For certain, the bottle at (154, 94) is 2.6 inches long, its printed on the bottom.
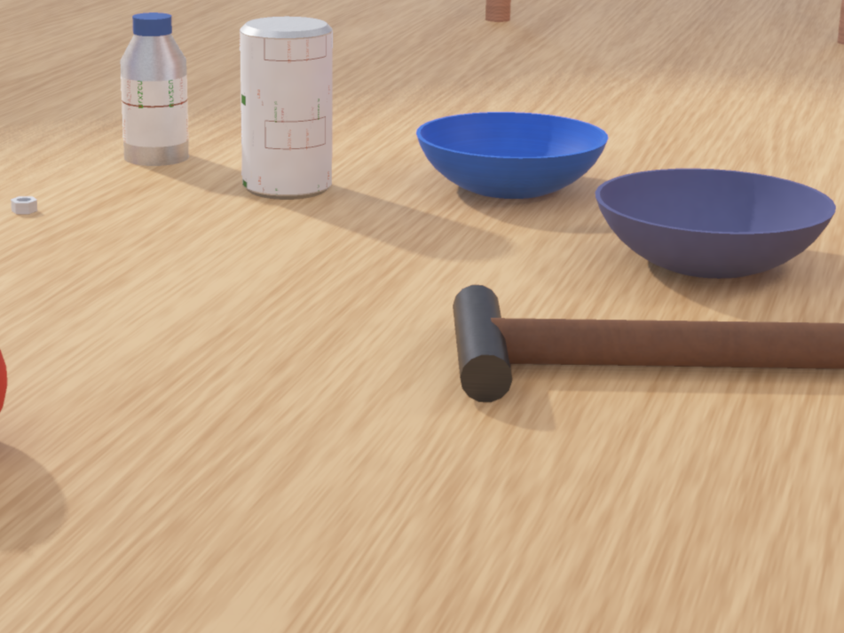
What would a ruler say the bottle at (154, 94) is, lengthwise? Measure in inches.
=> 2.6 inches, as you mentioned.
